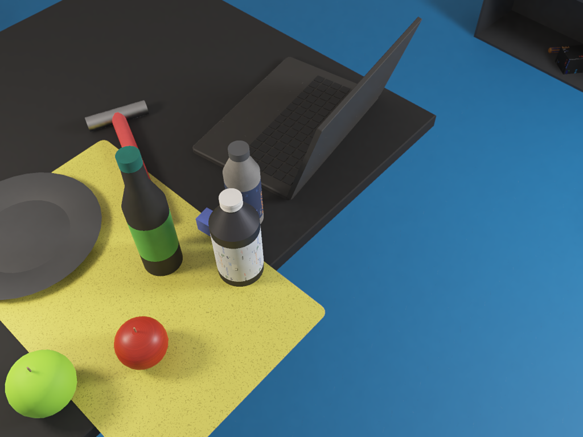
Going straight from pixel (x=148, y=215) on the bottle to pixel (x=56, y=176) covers 30.8cm.
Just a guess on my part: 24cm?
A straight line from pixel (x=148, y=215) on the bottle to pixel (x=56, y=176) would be 30.8cm long.
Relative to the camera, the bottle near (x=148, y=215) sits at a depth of 76.5cm.
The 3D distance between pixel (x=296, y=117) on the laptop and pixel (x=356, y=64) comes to 129.8cm.
